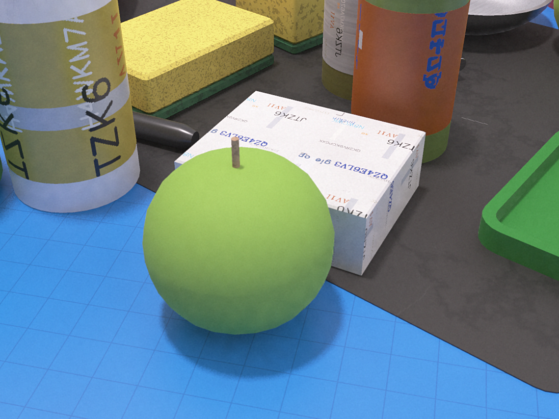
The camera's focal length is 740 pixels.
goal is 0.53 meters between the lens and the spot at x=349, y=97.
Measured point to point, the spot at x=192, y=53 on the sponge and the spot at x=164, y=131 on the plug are 0.05 meters apart.
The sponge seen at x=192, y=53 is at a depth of 0.38 meters.
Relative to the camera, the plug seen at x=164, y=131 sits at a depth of 0.35 meters.
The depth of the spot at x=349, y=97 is 0.4 meters.
